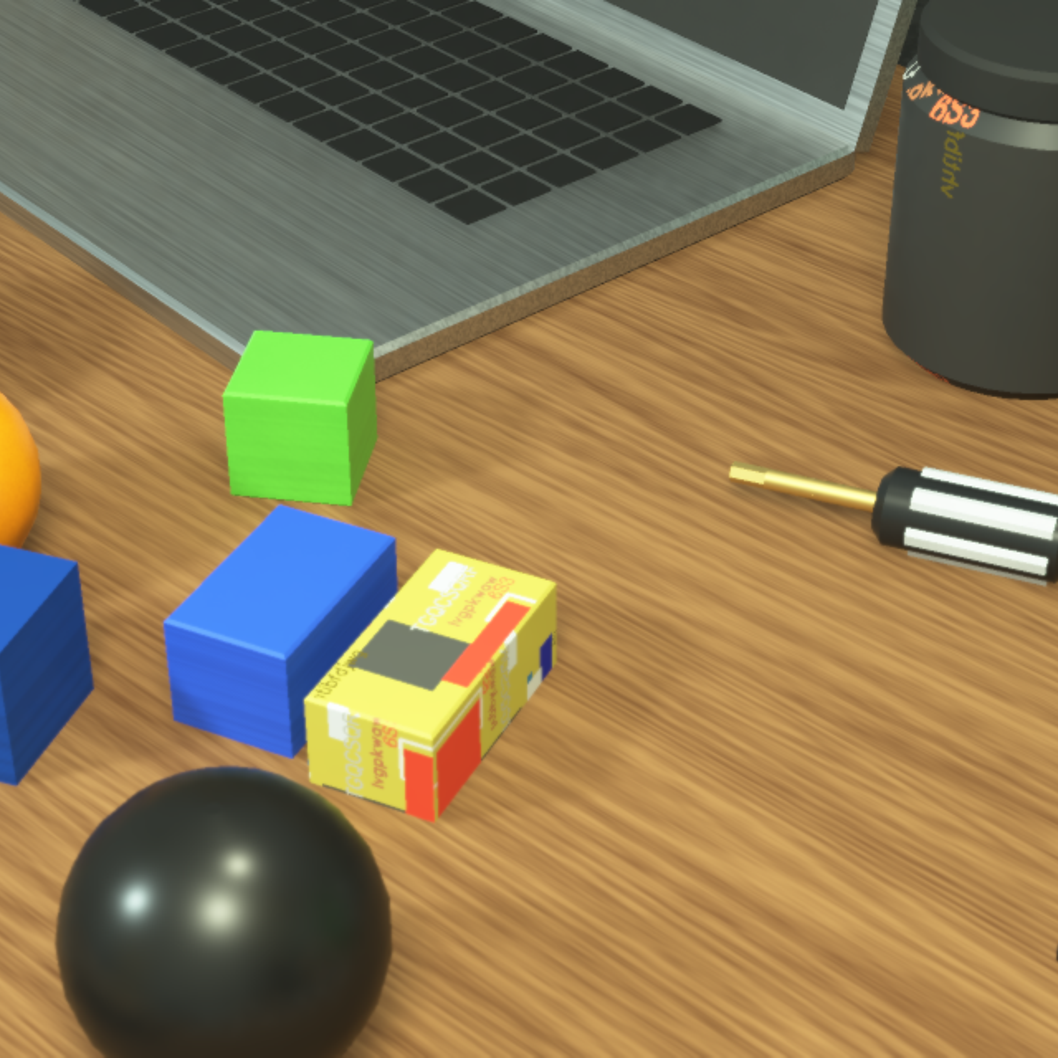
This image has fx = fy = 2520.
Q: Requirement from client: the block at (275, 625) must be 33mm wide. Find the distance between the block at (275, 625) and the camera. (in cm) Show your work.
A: Real span ≈ 3.7 cm
Edge pixels: (205, 580), (336, 660)
Apparent span = √((336 - 205)² + (660 - 580)²) = 153 px
Distance from the camera = focal length × real span / apparent span = 2520 × 3.7 / 153 = 60.9 cm
